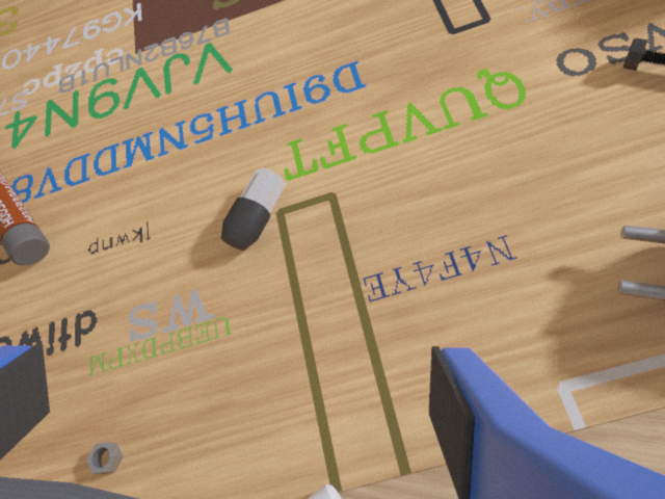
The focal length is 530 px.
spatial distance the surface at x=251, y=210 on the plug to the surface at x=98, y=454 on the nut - 0.103 m.
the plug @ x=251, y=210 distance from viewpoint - 0.204 m.
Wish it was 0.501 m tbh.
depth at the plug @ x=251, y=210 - 0.204 m.
